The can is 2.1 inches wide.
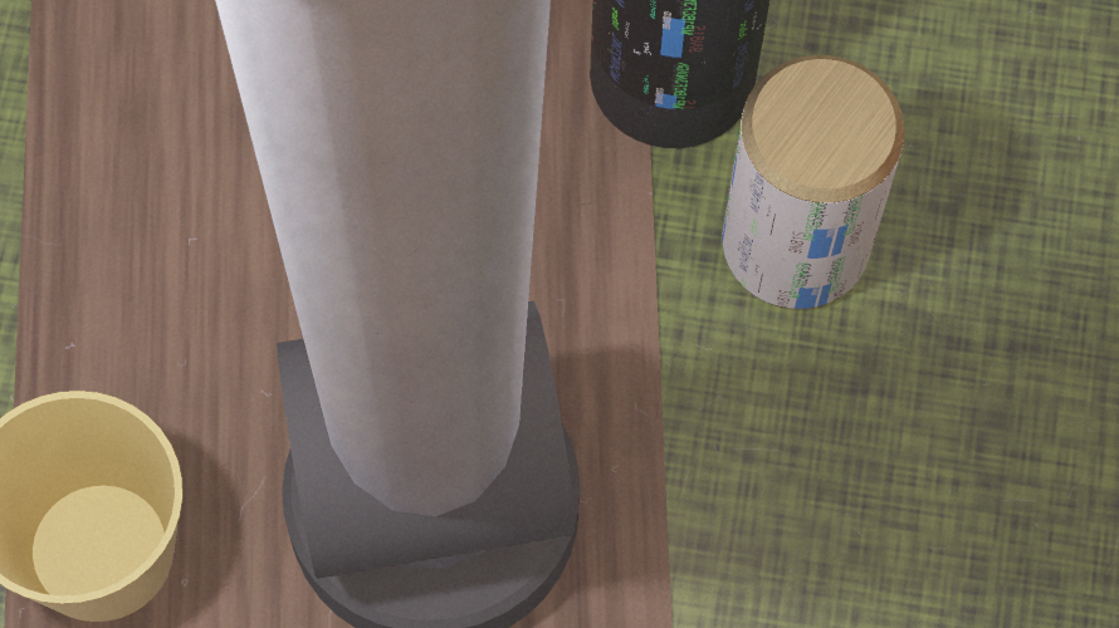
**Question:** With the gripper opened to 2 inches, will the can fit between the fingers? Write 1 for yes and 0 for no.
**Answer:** 0

